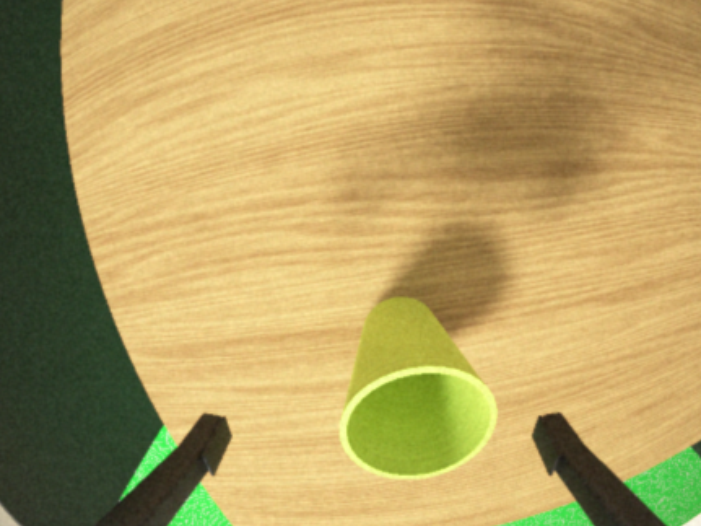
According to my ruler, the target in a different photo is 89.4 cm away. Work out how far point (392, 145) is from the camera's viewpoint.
20 cm
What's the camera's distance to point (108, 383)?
49.7 cm
